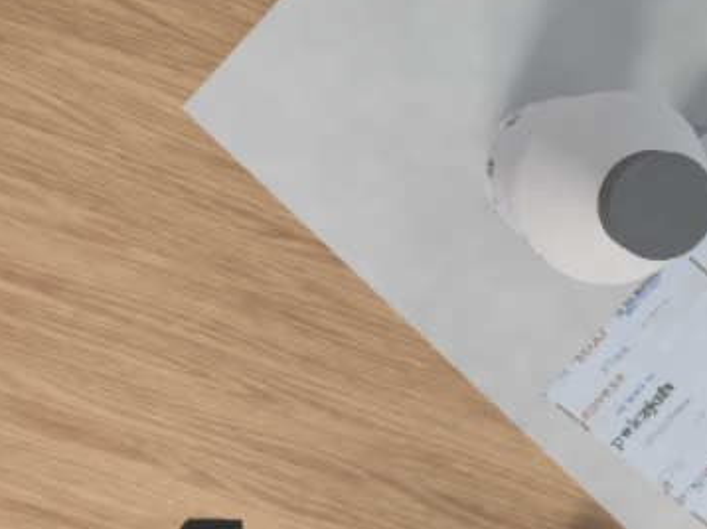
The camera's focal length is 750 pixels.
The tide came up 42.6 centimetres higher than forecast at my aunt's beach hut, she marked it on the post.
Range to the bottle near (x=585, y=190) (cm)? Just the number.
22.2
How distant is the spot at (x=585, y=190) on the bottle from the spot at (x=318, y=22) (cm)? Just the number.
18.1
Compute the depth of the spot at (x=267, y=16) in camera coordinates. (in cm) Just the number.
35.7
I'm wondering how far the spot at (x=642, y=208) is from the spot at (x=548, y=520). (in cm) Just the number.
25.3
